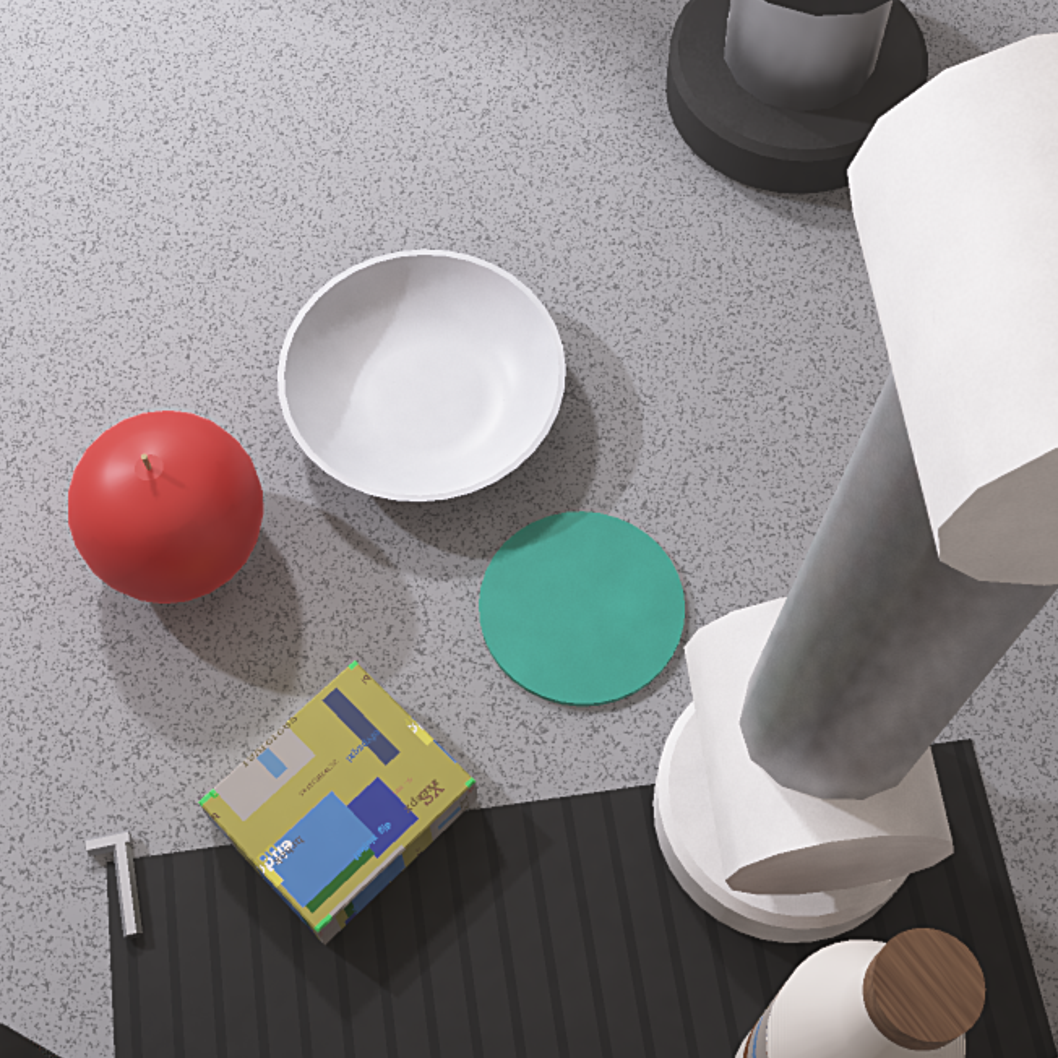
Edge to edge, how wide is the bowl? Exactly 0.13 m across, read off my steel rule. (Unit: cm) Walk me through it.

True size = 13.0 cm (your figure)
There's nothing to calculate: the width is 13.0 cm.
